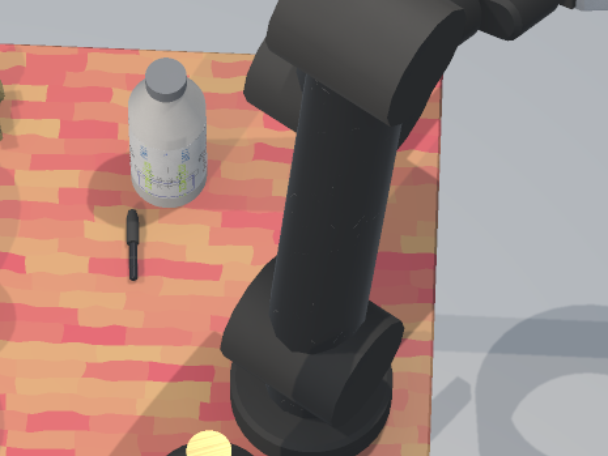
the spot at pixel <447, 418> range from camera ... 4.5 m
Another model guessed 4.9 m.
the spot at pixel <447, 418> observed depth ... 4.5 m
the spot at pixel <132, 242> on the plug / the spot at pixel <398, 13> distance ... 0.5 m
